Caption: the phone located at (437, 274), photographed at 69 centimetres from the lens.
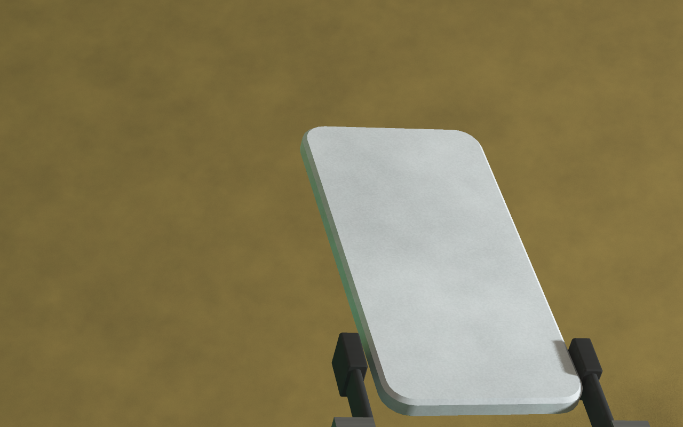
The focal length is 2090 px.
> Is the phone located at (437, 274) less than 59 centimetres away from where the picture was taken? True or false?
false
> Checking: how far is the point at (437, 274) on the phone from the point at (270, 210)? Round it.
126 centimetres
